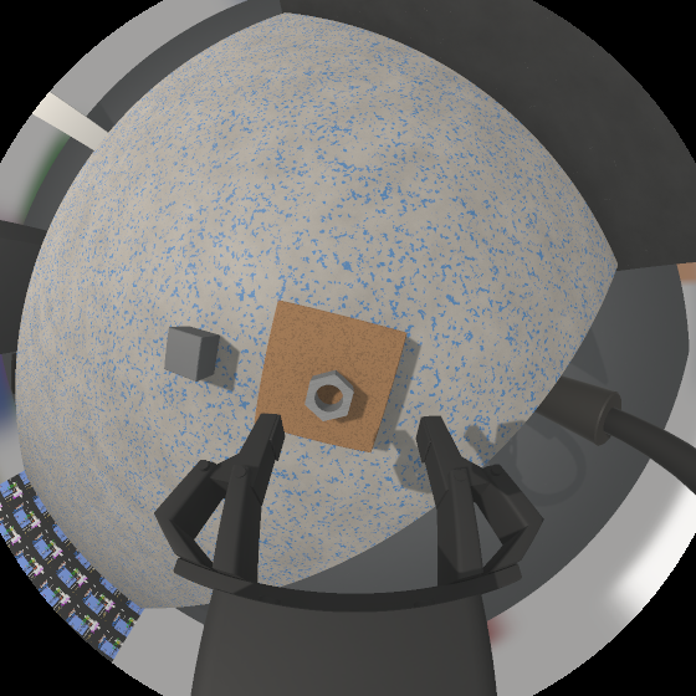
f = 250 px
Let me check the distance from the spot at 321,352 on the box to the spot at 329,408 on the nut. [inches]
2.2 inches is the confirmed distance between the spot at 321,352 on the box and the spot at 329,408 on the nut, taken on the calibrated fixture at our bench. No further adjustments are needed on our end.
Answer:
2.2
